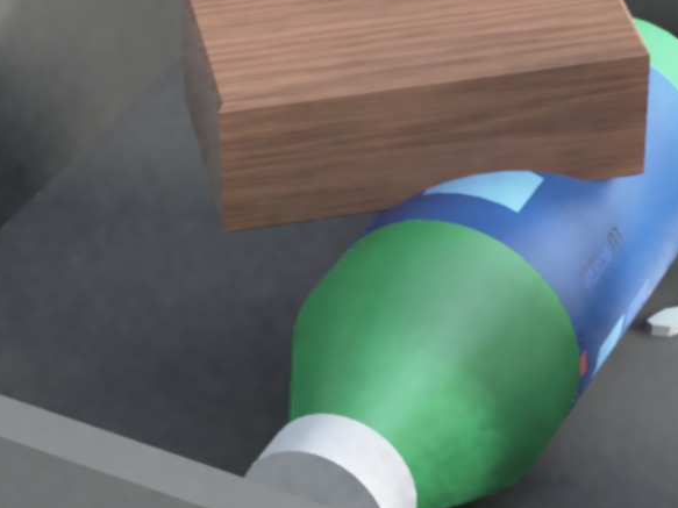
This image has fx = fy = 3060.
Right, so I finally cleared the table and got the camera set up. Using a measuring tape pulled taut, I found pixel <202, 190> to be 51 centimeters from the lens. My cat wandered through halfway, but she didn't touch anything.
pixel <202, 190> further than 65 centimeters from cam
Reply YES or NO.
NO

